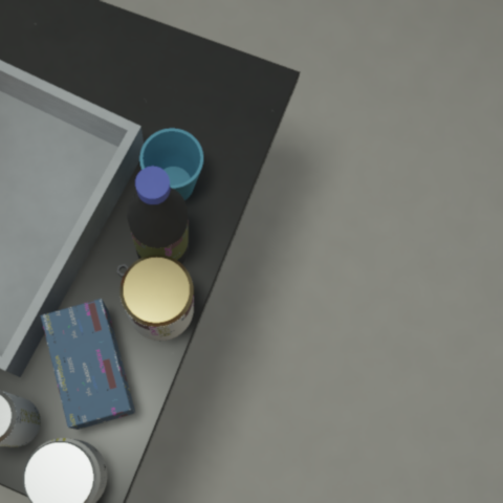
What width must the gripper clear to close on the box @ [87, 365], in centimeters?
Close to 6.8 cm.
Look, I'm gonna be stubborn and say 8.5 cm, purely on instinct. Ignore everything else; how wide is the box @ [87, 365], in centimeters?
6.8 cm or so.
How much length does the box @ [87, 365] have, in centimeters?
12.2 cm end to end.
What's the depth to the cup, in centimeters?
93.5 cm or so.
